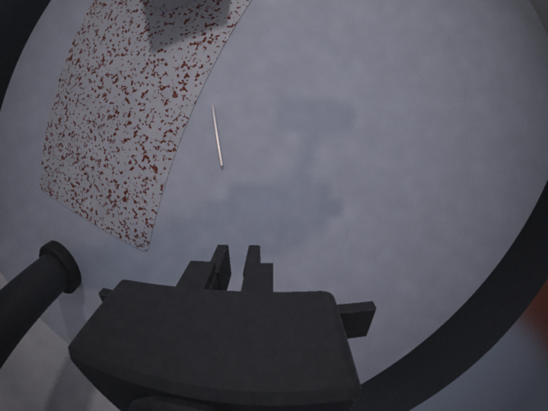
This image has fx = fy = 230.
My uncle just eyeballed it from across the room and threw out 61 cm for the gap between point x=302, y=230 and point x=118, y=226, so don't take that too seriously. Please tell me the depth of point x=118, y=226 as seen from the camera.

approximately 23.7 cm

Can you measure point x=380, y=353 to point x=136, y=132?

approximately 51 cm

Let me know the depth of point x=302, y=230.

approximately 24.8 cm

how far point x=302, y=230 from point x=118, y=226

approximately 22.1 cm

